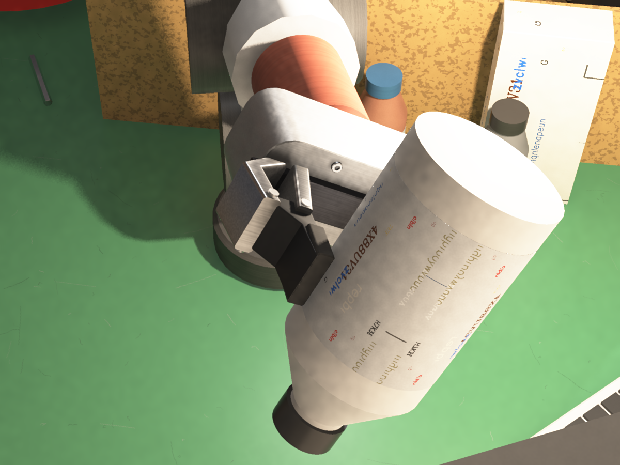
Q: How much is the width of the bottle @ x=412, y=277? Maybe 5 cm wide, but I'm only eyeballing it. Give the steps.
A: Depth ≈ 44.0 cm
Edges: (331, 248), (467, 339)
Size in pixels = √((467 - 331)² + (339 - 248)²) = 164 px
Focal length ≈ 1140 px
Physical size = depth · size in pixels / focal length = 44.0 · 164 / 1140 = 6.3 cm
